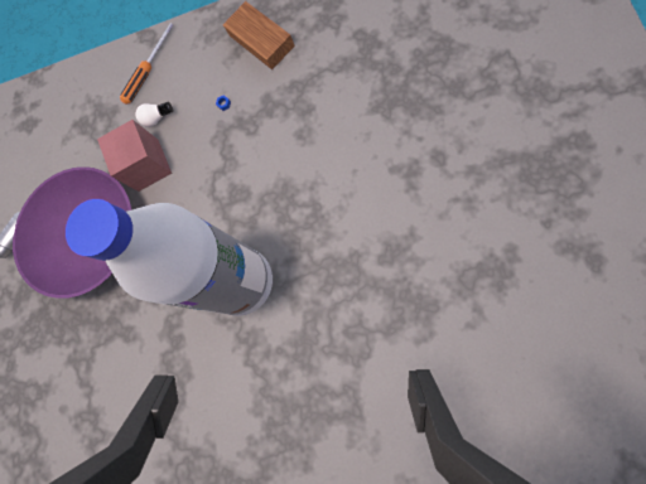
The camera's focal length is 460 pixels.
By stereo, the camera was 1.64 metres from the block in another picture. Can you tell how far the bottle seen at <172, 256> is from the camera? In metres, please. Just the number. 0.27
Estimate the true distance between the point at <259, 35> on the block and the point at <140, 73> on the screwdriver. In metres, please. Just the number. 0.14
